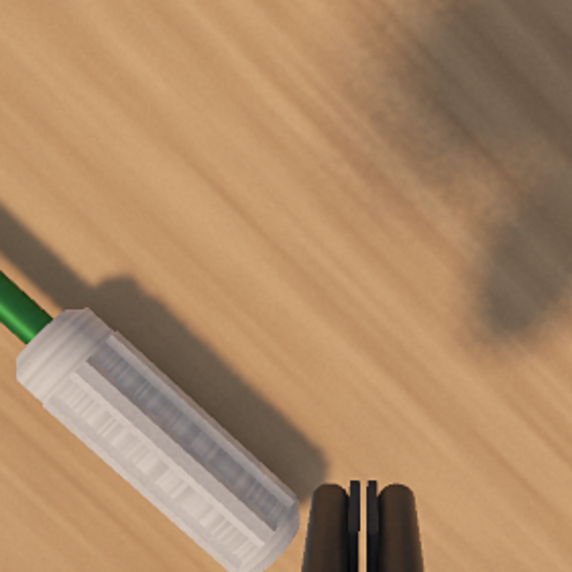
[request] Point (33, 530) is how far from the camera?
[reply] Approx. 20.3 centimetres.
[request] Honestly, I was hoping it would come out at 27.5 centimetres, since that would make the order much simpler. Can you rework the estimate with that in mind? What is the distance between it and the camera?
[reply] Approx. 20.3 centimetres.
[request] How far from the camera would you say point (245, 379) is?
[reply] Approx. 19.4 centimetres.
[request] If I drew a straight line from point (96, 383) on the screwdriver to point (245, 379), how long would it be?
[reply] Approx. 3.3 centimetres.
